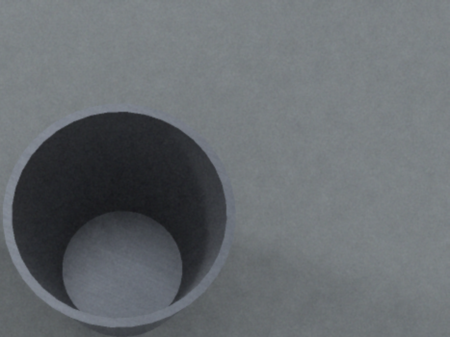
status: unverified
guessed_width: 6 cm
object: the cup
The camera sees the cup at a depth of 46 cm.
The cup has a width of 8 cm.
